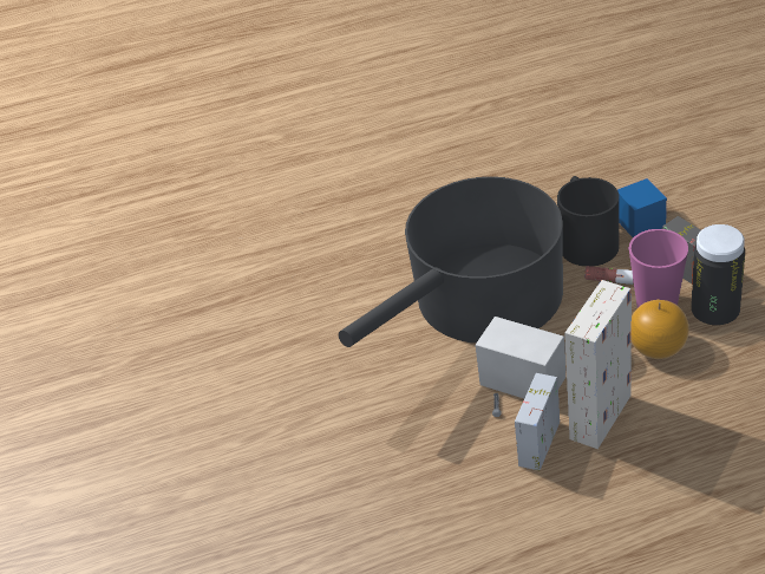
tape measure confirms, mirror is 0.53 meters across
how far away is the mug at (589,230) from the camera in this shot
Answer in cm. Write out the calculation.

Physical size ≈ 7.5 cm
Edges: (562, 221), (619, 221)
Apparent size = 619 − 562 = 57 px
Focal length ≈ 1290 px
Depth = focal length × physical size / apparent size = 1290 × 7.5 / 57 = 169.7 cm
